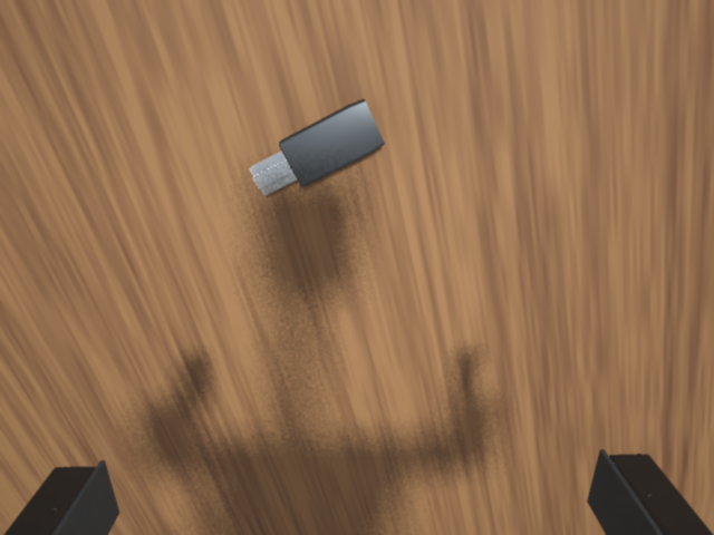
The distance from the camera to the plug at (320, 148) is 16.5 cm.
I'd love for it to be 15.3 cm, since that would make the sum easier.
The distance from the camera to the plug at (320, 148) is 16.5 cm.
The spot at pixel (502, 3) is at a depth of 15.8 cm.
